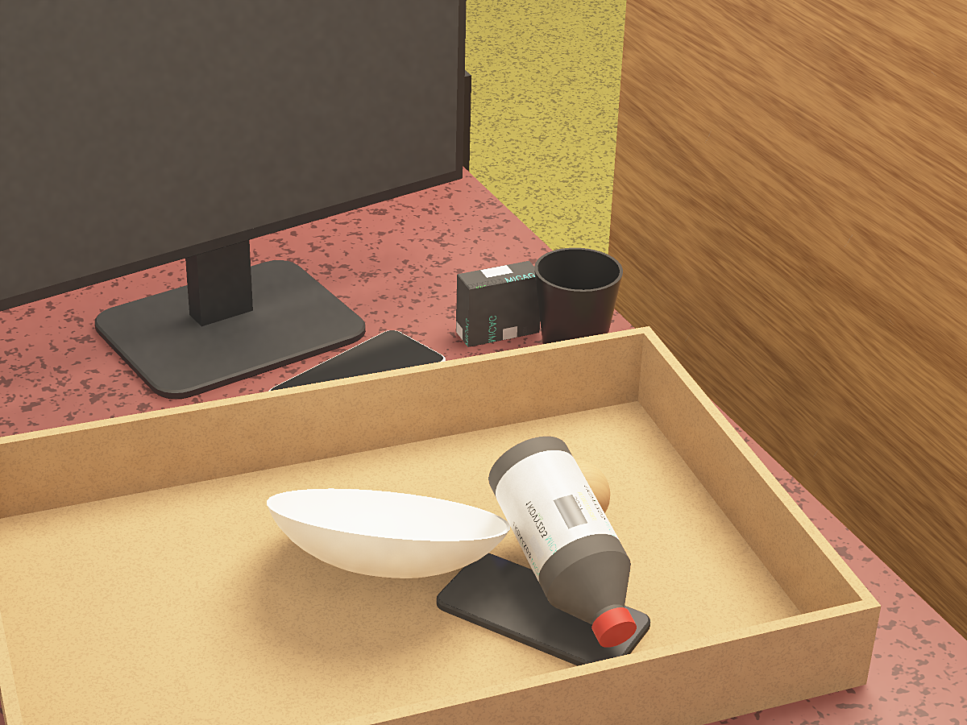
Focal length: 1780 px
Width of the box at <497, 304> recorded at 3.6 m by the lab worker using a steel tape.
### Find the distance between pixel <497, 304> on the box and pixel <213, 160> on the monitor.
0.29 m

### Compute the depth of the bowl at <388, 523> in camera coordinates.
1.44 m

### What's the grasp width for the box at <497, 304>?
Roughly 0.08 m. The 3.6 m figure must have the wrong number or unit.

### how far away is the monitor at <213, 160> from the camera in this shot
1.6 m

